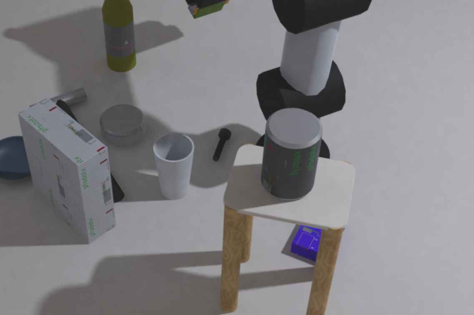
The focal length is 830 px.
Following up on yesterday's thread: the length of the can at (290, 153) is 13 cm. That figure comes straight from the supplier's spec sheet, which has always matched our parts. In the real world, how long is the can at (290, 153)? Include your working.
Real size = 13.0 cm (from the question)
No estimate is needed, so the answer is 13.0 cm.
